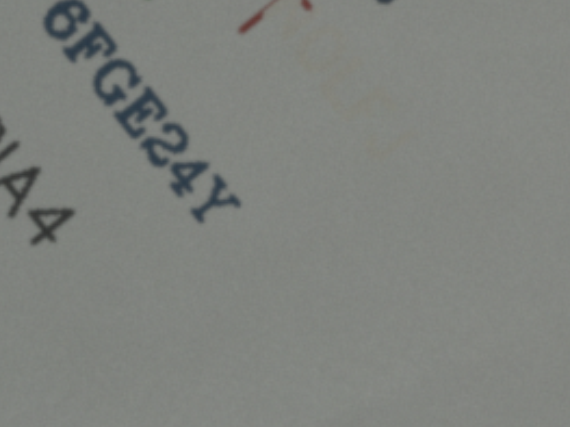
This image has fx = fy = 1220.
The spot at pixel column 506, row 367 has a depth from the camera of 13.9 cm.
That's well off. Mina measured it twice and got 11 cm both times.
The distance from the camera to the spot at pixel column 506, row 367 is 11 cm.
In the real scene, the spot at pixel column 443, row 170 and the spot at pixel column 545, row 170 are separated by 0.9 cm, point to point.
